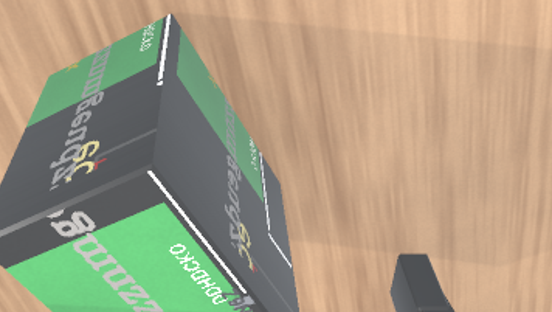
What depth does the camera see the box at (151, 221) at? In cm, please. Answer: ~10.7 cm
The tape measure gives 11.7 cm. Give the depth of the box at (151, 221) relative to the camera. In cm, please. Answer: 11.7 cm
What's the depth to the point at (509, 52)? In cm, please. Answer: ~18.1 cm
